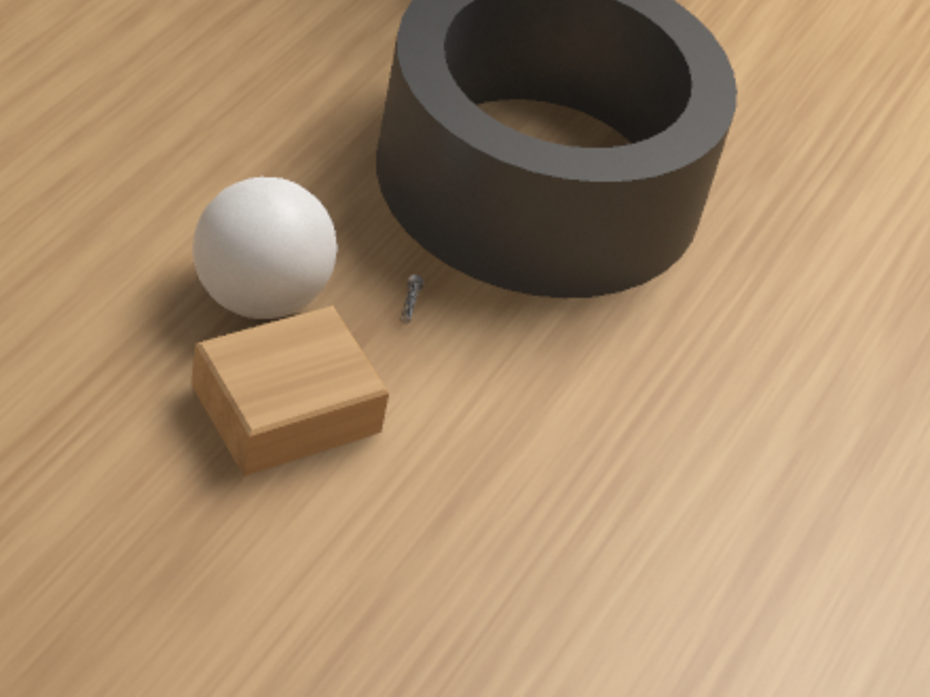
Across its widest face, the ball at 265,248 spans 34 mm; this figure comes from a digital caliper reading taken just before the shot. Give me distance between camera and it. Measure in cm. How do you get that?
Physical size = 3.4 cm, as given
Opposite edges: (193, 248), (335, 248)
Size in the image = 335 - 193 = 142 px
Focal length ≈ 2140 px
Depth = focal length * physical size / size in the image = 2140 * 3.4 / 142 = 51.2 cm
